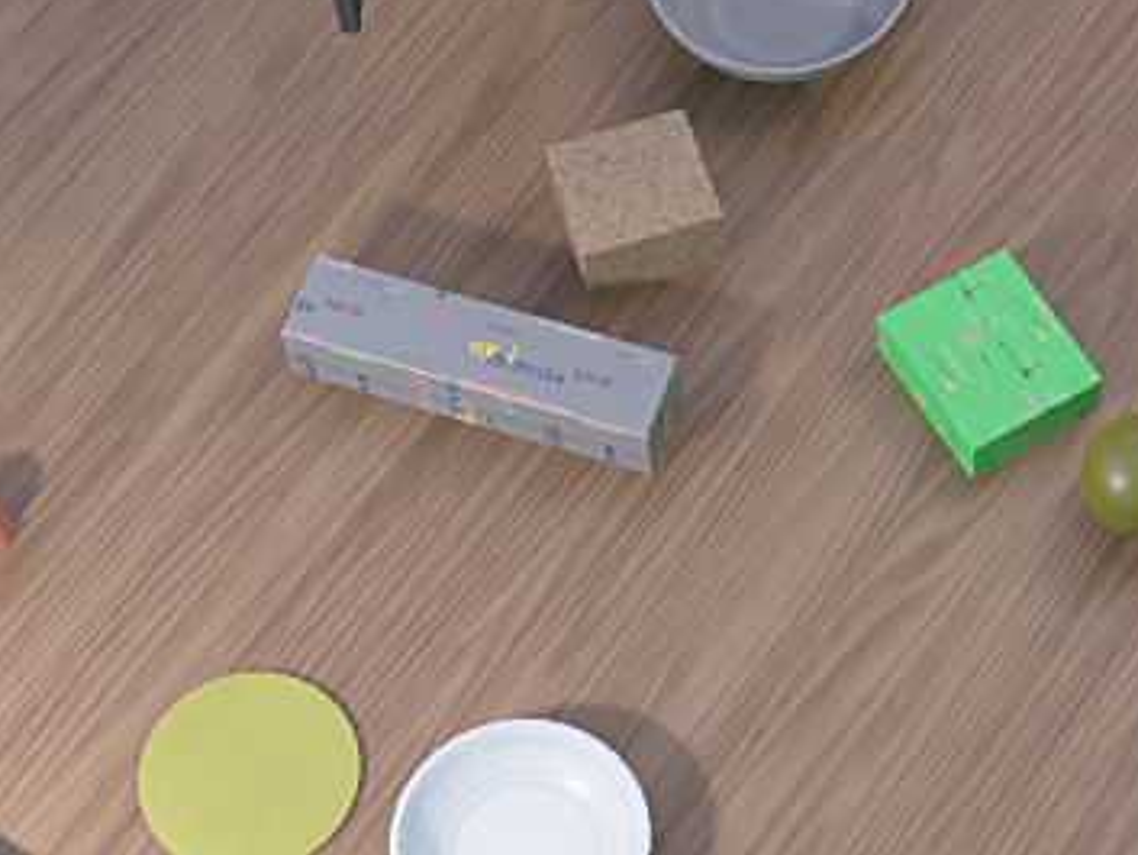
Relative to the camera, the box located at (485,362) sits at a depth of 1.37 m.
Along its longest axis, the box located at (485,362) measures 0.19 m.
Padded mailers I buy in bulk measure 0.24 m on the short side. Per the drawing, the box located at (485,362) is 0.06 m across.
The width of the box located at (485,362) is 0.06 m.
